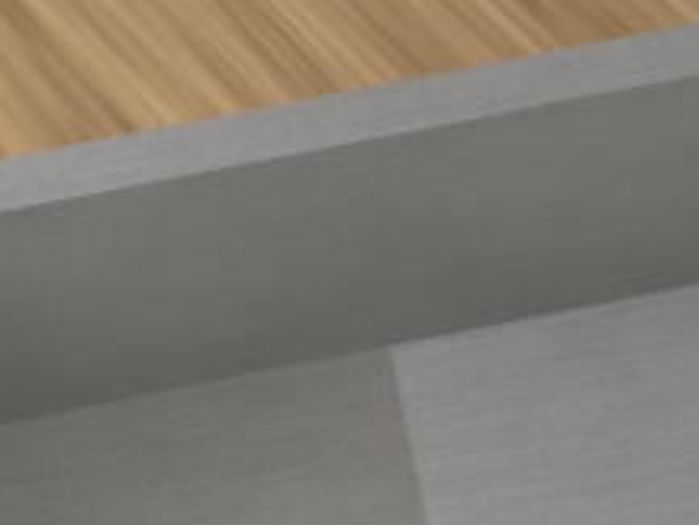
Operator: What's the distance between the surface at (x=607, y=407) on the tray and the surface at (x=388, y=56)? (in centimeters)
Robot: They're about 5.4 cm apart.
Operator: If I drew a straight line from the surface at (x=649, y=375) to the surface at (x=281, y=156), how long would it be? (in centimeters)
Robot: It's about 5.7 cm.
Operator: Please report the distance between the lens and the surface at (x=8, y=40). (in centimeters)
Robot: Roughly 23.8 cm from the viewpoint.
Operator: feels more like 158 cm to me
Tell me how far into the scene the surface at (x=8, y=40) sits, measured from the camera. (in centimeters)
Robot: Close to 23.8 cm.
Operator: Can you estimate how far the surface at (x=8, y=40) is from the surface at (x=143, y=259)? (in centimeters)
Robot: 6.4 cm or so.
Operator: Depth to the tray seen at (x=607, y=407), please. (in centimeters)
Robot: It's roughly 20.6 cm from the lens.
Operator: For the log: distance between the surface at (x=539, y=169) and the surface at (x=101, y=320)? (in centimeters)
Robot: Close to 4.7 cm.
